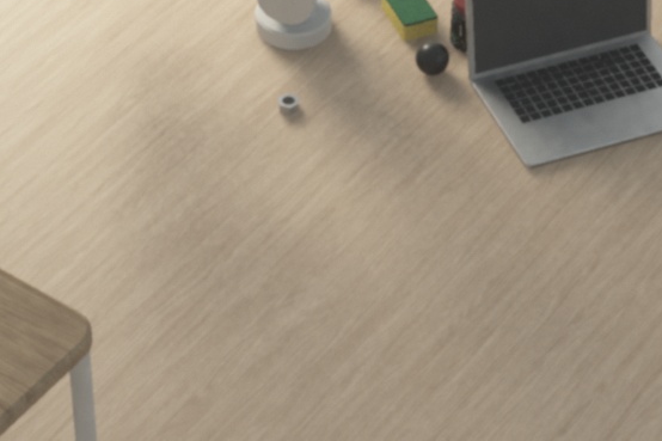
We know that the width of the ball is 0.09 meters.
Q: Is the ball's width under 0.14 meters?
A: Yes.
